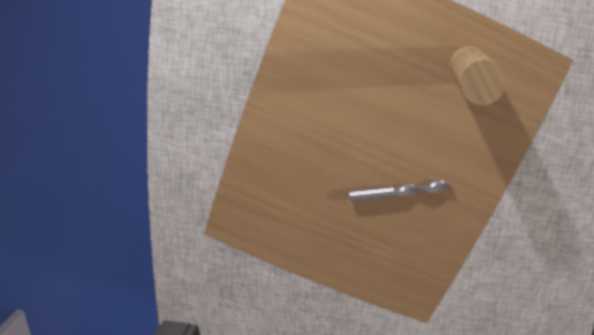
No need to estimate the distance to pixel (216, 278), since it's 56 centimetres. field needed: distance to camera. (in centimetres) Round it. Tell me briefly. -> Based on your figure, 56 centimetres.
